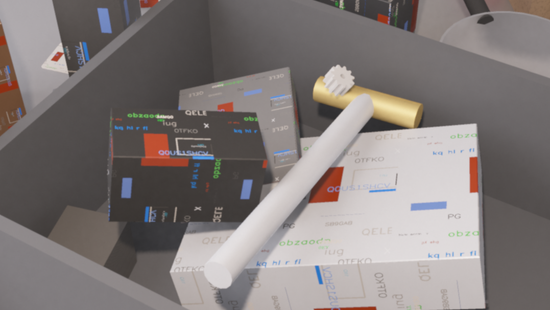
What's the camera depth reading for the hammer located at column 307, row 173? It's about 79 cm away.
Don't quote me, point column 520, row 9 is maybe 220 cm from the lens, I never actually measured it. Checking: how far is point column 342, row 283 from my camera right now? The depth is 76 cm.
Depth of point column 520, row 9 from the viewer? It's 118 cm away.
